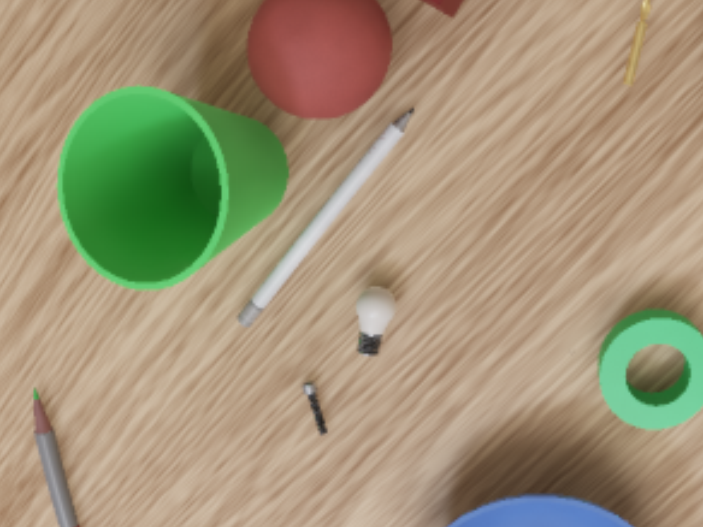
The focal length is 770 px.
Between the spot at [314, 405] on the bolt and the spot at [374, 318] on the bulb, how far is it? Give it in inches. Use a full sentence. Measured point to point, the spot at [374, 318] on the bulb and the spot at [314, 405] on the bolt are 2.6 in apart.
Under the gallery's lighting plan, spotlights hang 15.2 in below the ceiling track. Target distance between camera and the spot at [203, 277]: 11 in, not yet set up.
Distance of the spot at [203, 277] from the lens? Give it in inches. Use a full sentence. In camera coordinates, the spot at [203, 277] has a depth of 16.3 in.
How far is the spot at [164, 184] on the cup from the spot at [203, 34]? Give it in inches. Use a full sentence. The straight-line distance between the spot at [164, 184] on the cup and the spot at [203, 34] is 3.2 in.
